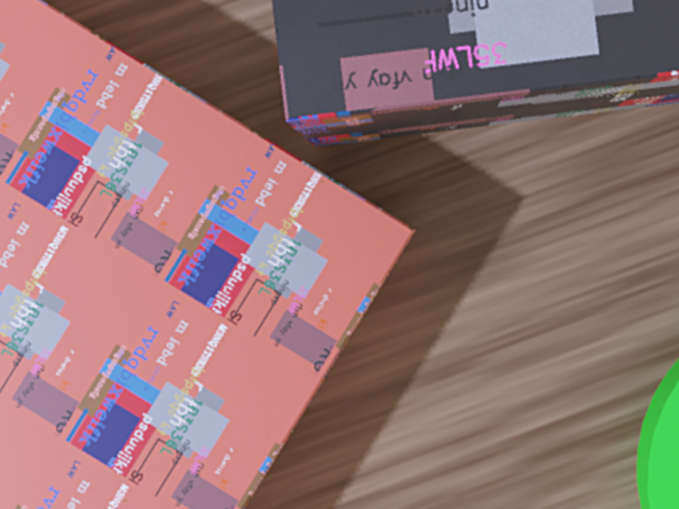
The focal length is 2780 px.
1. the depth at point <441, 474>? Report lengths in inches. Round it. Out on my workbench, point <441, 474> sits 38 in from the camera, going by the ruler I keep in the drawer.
38 in
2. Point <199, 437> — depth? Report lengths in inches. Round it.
36 in
